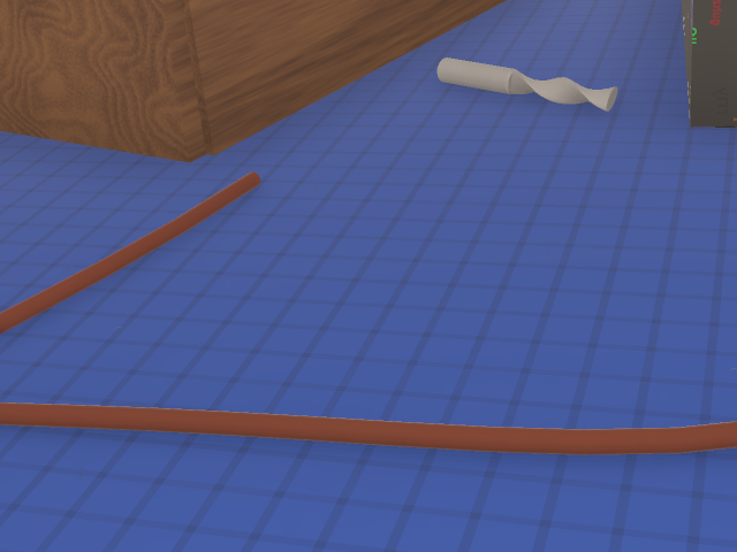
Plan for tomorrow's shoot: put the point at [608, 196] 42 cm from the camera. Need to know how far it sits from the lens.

The z-distance from the camera to the point at [608, 196] is 35.1 cm.

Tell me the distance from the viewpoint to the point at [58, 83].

The point at [58, 83] is at a depth of 43.3 cm.

